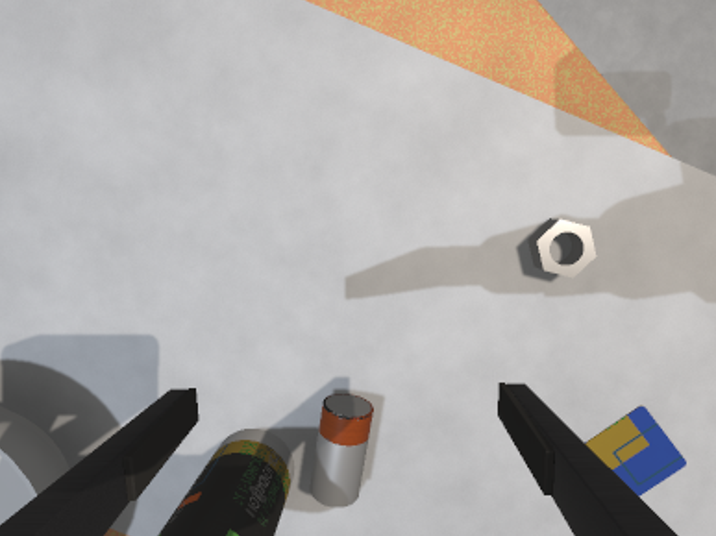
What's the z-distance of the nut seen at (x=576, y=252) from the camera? Approximately 26.3 cm
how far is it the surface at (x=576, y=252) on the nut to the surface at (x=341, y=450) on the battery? Approximately 19 cm
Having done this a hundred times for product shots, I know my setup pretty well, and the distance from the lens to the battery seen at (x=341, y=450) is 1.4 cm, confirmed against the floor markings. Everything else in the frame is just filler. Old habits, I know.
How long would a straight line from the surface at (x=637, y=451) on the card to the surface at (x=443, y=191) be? Approximately 22 cm
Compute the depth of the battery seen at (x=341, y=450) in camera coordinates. I think there's been a mix-up: it looks like 26.4 cm, not 1.4 cm.
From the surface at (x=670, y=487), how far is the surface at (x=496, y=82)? Approximately 29.6 cm
